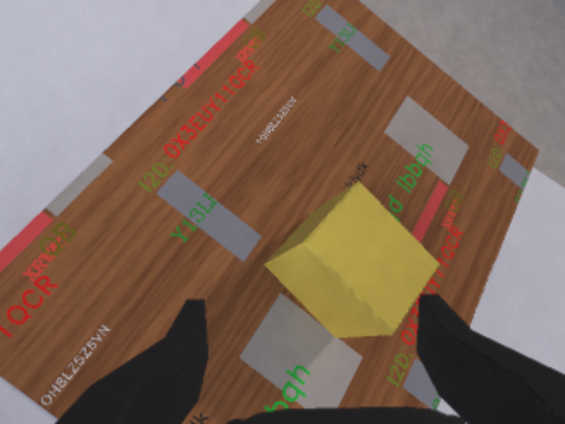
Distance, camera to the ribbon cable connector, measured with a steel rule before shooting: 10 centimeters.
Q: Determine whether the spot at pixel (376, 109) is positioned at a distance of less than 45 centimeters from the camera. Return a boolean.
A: True
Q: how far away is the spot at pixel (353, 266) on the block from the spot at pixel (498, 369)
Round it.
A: 12 centimeters
